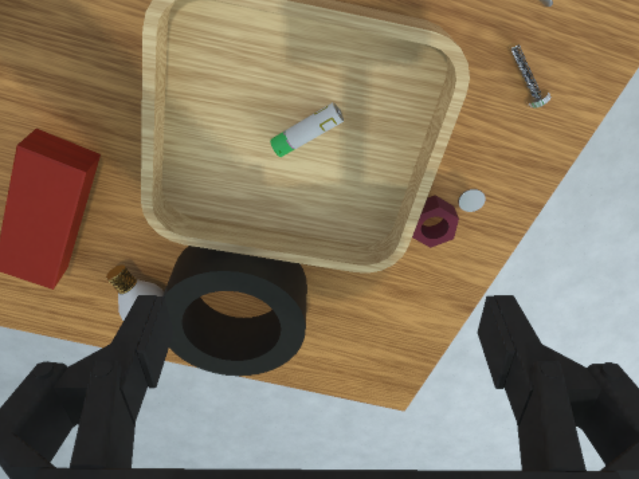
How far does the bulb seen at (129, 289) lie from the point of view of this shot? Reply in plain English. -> Looks like 40 cm.
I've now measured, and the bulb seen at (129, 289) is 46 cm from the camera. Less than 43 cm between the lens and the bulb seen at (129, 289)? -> nope
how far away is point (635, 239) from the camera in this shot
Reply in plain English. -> The depth is 153 cm.
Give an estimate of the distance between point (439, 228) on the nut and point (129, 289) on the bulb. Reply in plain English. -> I get 29 cm.
